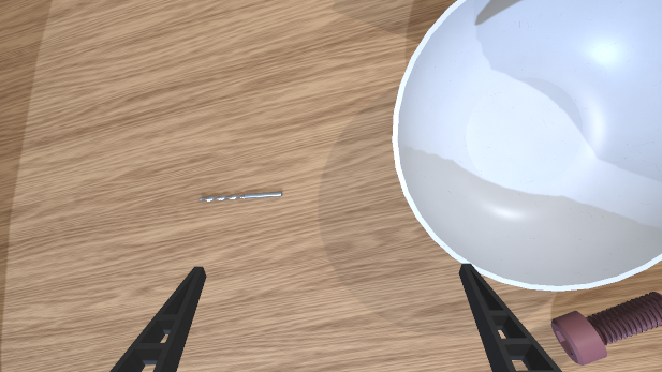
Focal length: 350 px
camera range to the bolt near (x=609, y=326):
22 centimetres
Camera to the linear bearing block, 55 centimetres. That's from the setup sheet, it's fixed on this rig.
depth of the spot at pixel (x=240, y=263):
27 centimetres
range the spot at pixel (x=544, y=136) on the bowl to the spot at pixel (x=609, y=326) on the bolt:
13 centimetres
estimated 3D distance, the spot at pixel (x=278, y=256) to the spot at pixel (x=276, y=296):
3 centimetres
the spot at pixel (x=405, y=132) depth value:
21 centimetres
